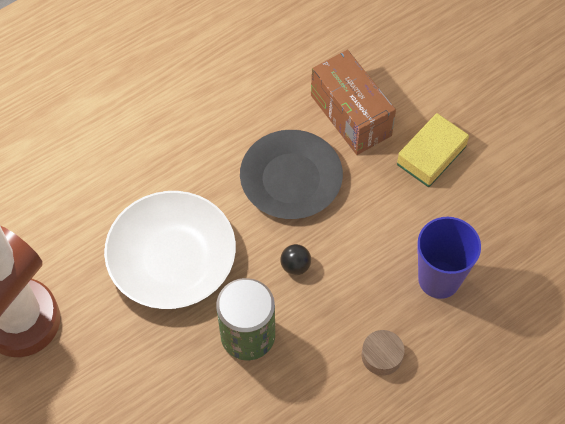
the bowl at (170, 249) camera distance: 1.58 metres
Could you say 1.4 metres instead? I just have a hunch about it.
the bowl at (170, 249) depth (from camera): 1.58 metres
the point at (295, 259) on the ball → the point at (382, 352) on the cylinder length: 0.17 metres
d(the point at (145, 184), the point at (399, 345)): 0.44 metres
